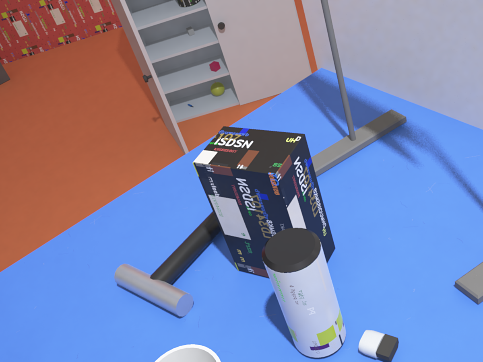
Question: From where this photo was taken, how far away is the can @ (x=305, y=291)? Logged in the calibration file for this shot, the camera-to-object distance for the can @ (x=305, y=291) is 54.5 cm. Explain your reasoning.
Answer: Depth = 54.5 cm (given)
Answer: 54.5 cm
